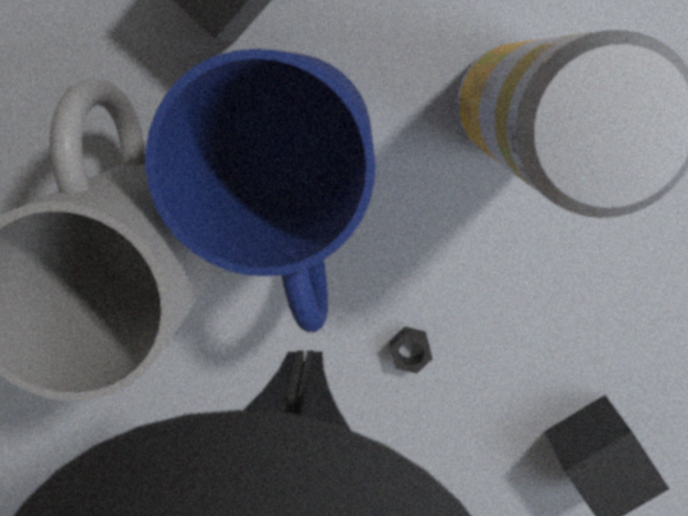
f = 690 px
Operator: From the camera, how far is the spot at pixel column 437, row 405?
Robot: 35.8 cm
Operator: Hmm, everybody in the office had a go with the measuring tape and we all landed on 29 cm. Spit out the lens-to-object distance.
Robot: 29 cm
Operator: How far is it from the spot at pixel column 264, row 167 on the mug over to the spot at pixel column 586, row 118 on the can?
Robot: 13.9 cm
